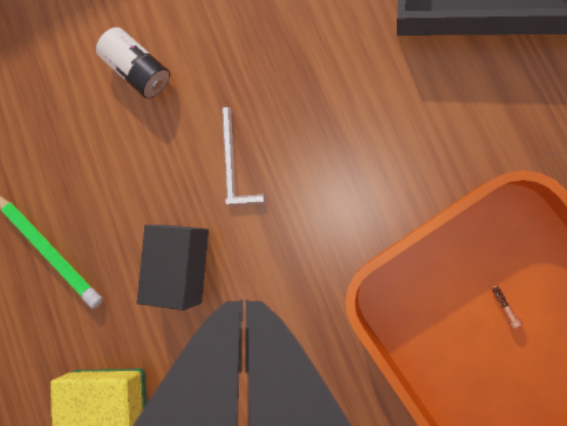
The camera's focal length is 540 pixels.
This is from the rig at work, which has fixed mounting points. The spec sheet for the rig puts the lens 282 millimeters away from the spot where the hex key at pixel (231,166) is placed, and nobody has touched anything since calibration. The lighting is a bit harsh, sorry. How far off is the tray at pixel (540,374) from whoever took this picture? approx. 253 millimeters
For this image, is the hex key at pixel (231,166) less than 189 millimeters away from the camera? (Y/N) N
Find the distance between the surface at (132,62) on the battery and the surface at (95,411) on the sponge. approx. 178 millimeters
